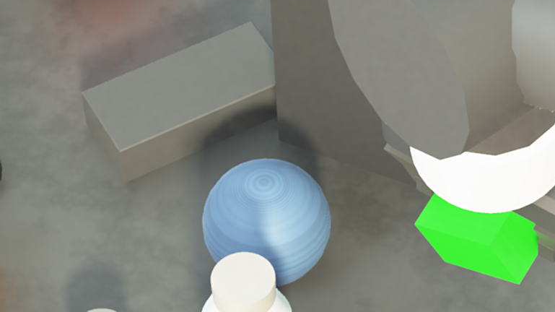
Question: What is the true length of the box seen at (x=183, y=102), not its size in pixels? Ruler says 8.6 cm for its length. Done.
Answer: 8.6 cm

